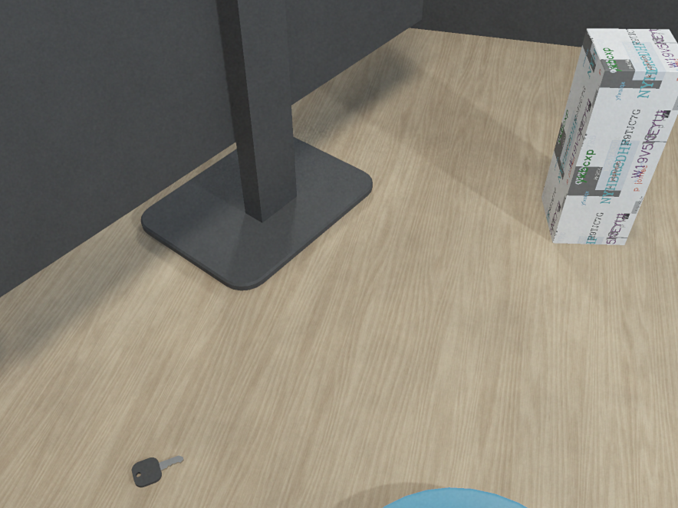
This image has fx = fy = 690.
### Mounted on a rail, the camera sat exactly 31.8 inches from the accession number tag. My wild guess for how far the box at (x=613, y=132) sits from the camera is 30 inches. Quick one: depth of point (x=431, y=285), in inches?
26.6 inches

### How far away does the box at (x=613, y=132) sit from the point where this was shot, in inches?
24.3 inches

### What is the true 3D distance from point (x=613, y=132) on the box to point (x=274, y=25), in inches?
12.3 inches

